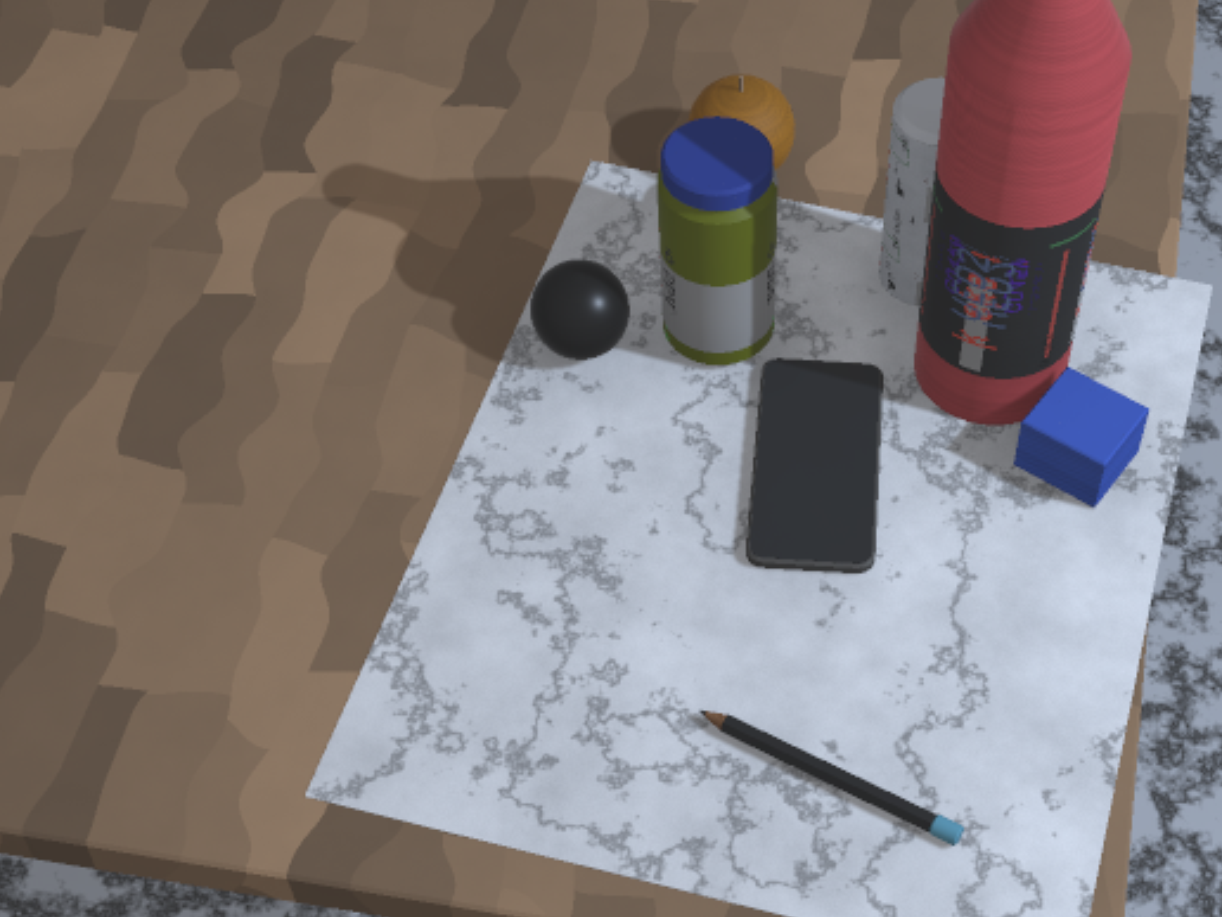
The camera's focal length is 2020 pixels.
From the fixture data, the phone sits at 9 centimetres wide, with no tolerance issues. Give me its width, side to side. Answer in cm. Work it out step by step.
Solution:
Physical size ≈ 9.0 cm, as given
So the width is 9.0 cm.
